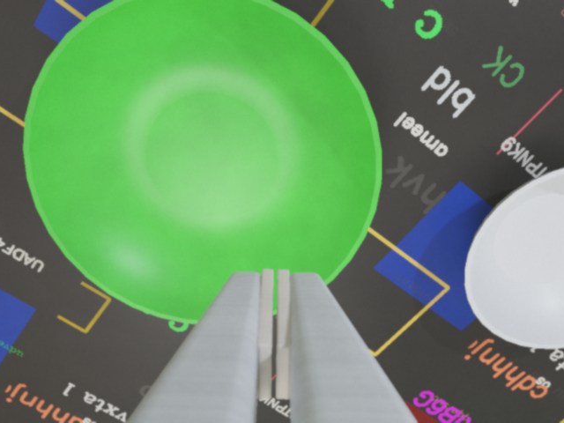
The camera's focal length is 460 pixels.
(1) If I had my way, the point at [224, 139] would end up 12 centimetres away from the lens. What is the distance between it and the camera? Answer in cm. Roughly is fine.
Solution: 27 centimetres.
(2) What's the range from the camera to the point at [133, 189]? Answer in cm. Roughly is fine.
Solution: 29 centimetres.
